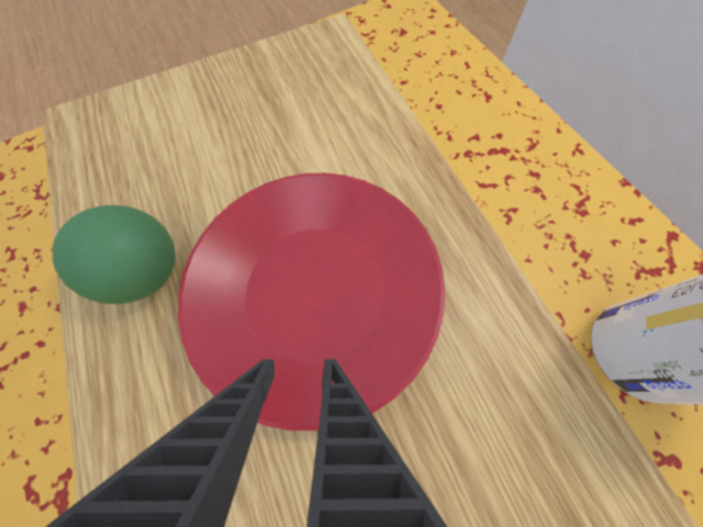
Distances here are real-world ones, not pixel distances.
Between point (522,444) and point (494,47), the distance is 146 centimeters.
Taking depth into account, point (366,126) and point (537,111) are 16 centimeters apart.
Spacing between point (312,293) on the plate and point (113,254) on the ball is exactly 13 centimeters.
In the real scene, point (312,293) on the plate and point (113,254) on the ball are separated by 13 centimeters, point to point.
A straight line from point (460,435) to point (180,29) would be 179 centimeters long.
